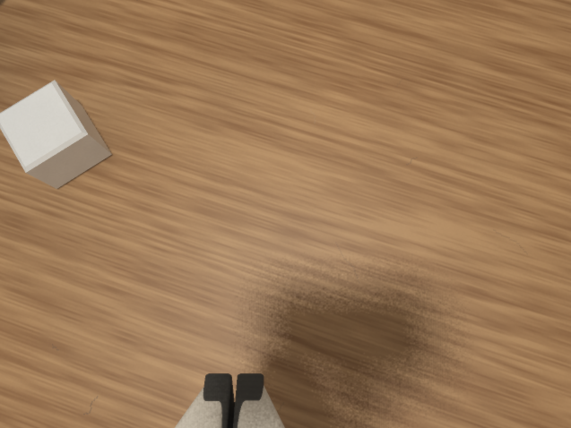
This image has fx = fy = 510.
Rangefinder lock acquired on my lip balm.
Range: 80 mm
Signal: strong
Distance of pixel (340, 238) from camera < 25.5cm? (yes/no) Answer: Yes.
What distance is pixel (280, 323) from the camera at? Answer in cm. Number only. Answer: 20.8
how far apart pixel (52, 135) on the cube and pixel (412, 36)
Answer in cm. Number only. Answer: 16
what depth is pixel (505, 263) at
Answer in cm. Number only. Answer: 20.9
